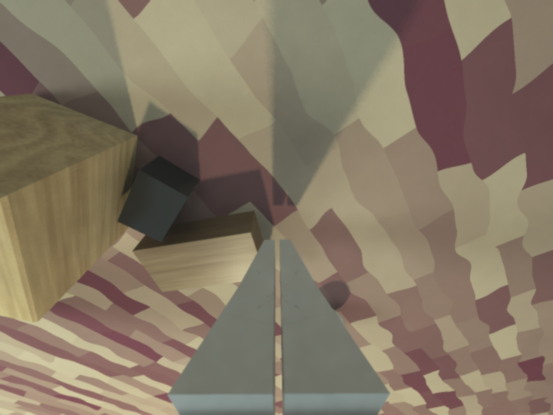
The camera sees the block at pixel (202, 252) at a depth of 12 centimetres.
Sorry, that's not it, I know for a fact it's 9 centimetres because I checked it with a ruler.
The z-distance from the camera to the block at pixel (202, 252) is 9 centimetres.
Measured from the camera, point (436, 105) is 7 centimetres away.
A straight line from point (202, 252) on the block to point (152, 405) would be 25 centimetres long.
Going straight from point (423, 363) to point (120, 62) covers 26 centimetres.
